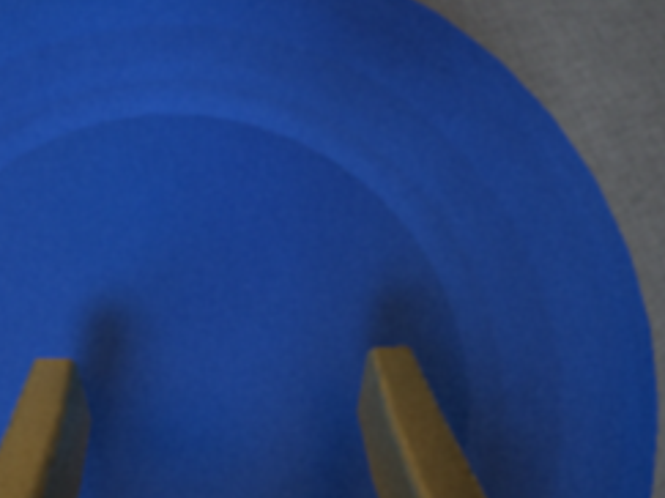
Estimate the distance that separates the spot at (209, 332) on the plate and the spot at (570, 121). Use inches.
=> It's about 5.5 inches.
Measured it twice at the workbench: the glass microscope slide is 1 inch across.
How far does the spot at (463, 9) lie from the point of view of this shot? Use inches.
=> 8.4 inches or so.
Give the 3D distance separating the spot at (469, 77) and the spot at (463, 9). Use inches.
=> Just about 1.7 inches.
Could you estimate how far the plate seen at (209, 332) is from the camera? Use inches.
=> Depth: 6.2 inches.
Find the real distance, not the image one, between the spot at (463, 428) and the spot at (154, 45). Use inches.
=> It comes to 5.4 inches.
